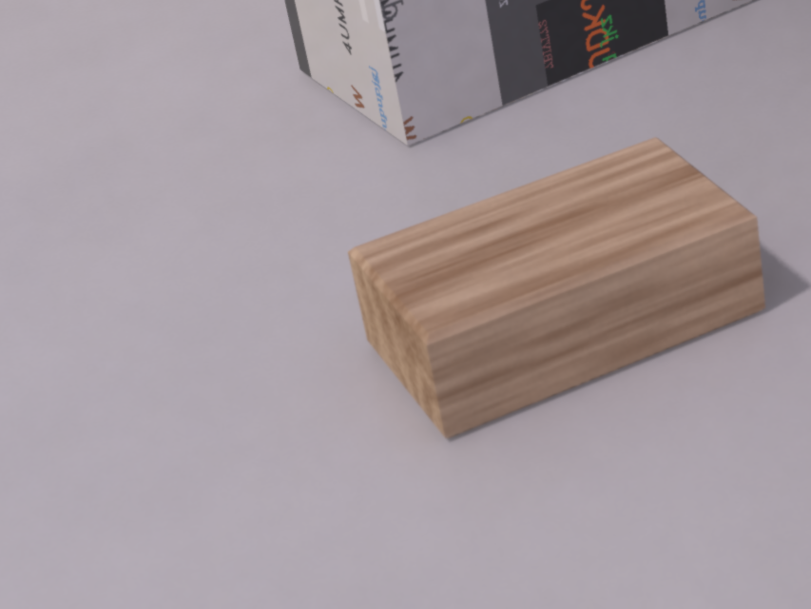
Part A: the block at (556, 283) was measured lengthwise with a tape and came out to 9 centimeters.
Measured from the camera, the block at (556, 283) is 43 centimeters away.
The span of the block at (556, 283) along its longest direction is 9 centimeters.
